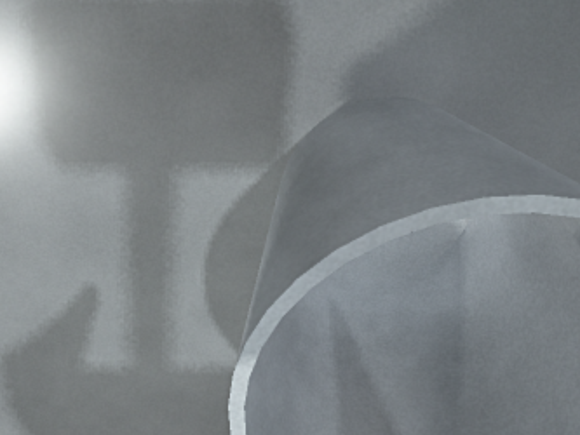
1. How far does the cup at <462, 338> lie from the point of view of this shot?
~18.3cm
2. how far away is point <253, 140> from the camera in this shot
~19.1cm
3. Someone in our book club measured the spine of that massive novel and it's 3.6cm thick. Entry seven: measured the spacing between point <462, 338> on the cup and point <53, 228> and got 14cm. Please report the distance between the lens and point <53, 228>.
~21cm
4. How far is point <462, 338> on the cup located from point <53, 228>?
14cm
